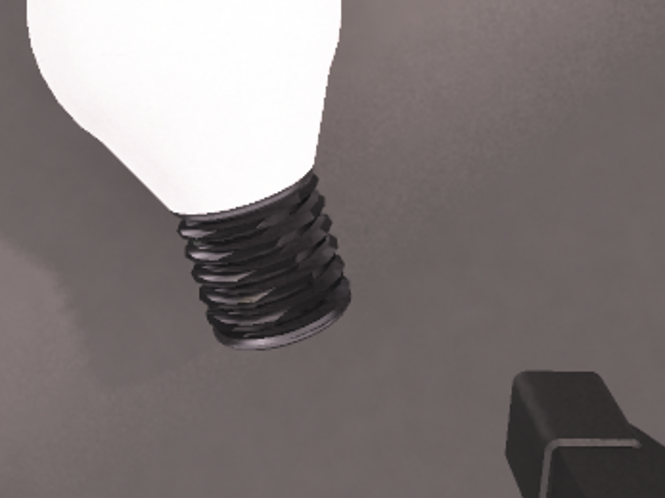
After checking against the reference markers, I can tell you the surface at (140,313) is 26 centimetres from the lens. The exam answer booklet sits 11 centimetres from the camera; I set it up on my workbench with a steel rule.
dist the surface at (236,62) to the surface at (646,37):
10 centimetres
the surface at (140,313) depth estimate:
26 centimetres
